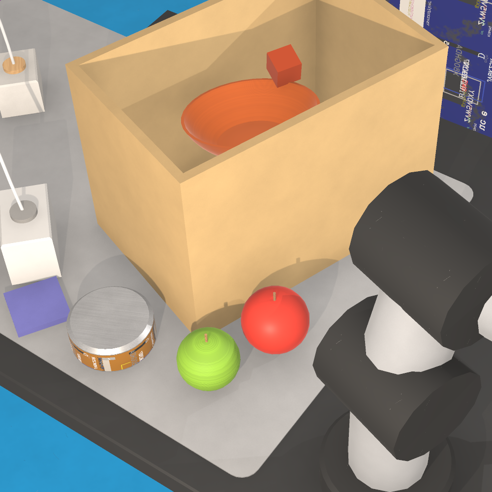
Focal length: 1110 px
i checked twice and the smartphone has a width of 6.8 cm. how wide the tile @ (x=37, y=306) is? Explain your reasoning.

Distance from the camera ≈ 112.4 cm
Edges: (11, 315), (64, 297)
Span in the image = √((64 − 11)² + (315 − 297)²) = 56 px
Real span = distance from the camera × span in the image ÷ focal length = 112.4 × 56 ÷ 1110 = 5.7 cm
